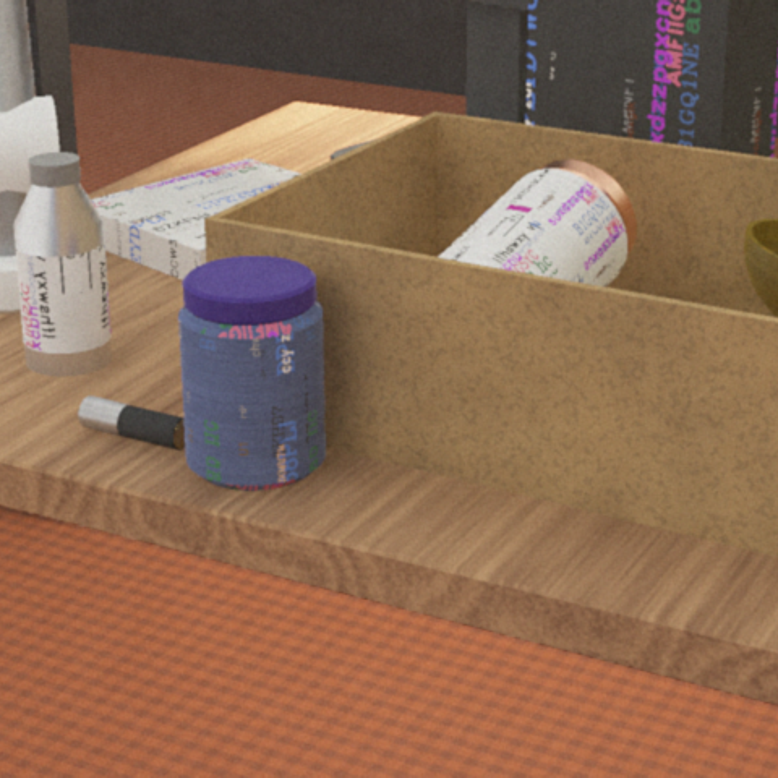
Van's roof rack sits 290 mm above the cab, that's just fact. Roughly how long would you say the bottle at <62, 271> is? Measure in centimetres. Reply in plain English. Around 13.4 centimetres, longest side.
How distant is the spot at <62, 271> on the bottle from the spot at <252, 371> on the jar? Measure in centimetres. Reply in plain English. Approximately 20.6 centimetres.
